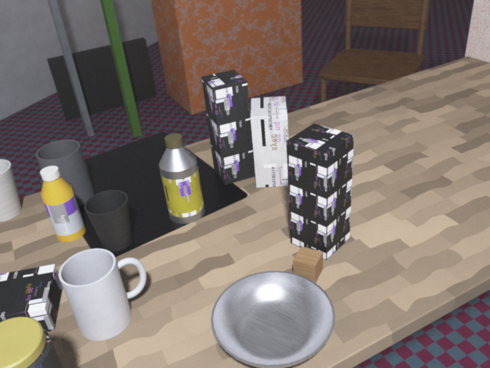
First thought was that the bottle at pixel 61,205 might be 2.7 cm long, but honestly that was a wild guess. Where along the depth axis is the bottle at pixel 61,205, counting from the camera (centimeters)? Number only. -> 84
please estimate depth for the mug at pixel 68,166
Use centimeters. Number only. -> 92.9
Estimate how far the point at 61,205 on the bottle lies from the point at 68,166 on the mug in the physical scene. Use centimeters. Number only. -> 11.6
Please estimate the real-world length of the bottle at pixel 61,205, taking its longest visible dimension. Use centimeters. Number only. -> 14.3
